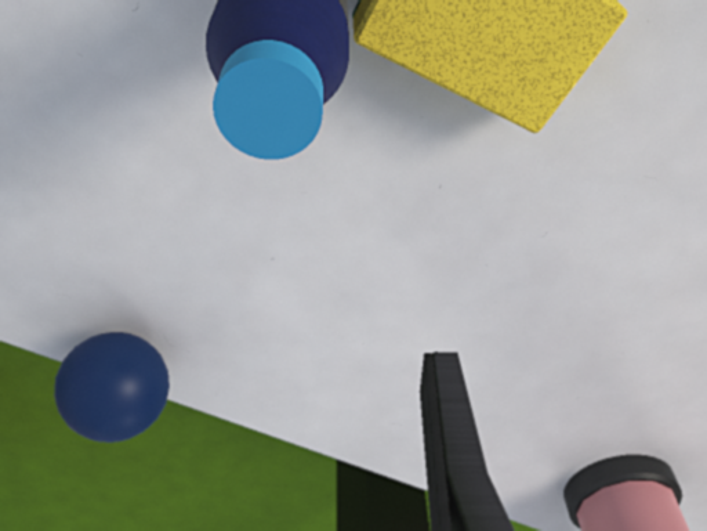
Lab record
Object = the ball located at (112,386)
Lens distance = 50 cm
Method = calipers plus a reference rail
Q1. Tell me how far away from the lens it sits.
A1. 50 cm

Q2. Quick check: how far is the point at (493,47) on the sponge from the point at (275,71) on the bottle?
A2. about 18.7 cm

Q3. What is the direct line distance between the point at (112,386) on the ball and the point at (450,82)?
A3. about 32.9 cm

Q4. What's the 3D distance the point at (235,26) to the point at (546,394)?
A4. about 48.6 cm

